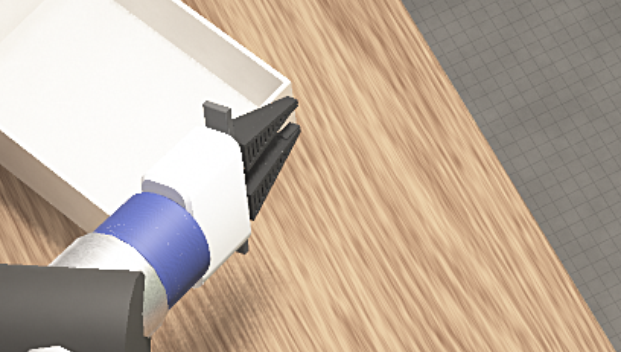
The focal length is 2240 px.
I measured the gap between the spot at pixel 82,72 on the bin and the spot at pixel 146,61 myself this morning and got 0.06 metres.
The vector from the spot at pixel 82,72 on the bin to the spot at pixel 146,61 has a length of 0.06 metres.
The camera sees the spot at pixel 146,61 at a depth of 2.08 metres.
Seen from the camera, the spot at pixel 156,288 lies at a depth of 1.58 metres.
